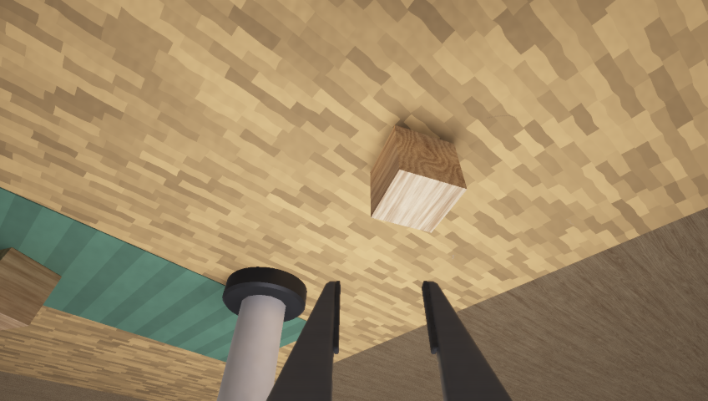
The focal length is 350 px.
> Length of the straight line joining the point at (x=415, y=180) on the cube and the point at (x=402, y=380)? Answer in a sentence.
It's about 263 centimetres.
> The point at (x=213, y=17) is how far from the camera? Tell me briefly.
Roughly 19 centimetres from the viewpoint.
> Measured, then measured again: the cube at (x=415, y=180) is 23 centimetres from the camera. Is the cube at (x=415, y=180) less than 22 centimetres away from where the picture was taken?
No
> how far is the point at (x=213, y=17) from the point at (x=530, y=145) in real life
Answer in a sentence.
It comes to 23 centimetres.
